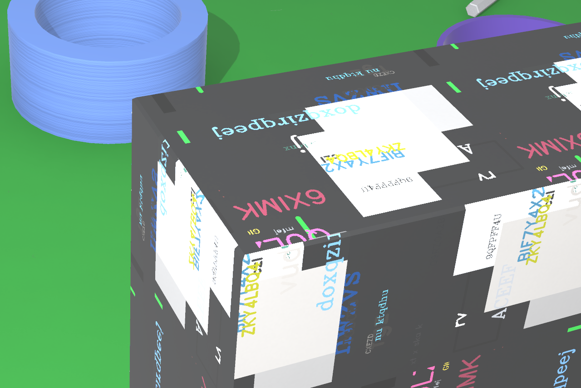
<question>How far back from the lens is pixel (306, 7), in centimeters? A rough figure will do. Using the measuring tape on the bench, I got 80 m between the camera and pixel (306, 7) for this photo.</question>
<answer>I think there's been a mix-up: it looks like 80 centimeters, not 80 m.</answer>
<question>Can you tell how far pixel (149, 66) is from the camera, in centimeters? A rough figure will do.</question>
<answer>Roughly 64 centimeters.</answer>
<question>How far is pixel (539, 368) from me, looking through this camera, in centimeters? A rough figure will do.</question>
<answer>Roughly 34 centimeters.</answer>
